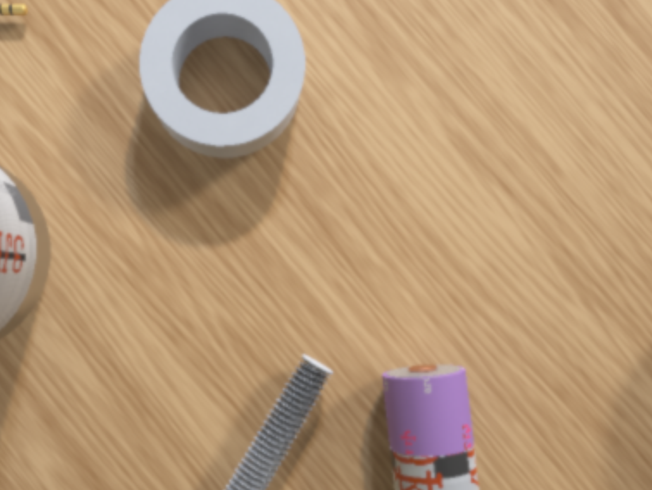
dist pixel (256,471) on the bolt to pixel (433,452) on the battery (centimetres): 6
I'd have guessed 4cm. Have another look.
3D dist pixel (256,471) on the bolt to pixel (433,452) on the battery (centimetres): 6
